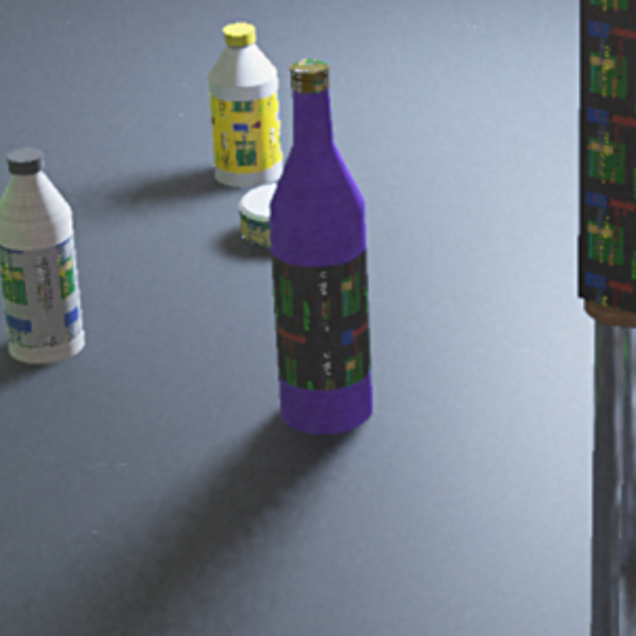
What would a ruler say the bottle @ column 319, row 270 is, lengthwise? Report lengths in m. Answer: 0.31 m
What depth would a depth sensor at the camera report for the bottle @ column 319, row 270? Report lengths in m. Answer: 1.59 m
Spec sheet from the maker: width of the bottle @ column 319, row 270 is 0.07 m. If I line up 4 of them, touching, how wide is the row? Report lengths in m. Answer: 0.28 m
